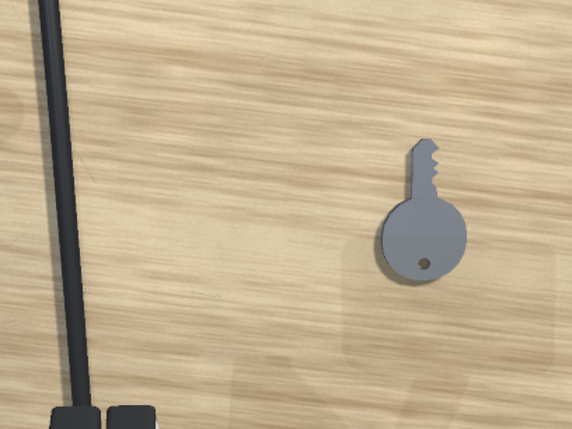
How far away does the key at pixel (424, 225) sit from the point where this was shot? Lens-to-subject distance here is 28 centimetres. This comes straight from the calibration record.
28 centimetres
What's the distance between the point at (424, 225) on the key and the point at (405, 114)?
3.6 centimetres
